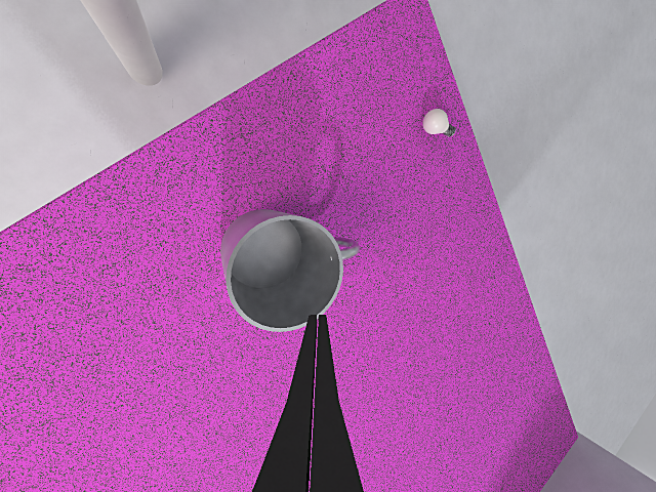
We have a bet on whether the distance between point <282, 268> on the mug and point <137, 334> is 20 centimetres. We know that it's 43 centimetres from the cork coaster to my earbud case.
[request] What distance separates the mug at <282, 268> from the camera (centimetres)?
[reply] The camera is 30.1 centimetres from the mug at <282, 268>.
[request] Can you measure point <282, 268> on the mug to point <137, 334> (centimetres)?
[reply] Just about 15.2 centimetres.
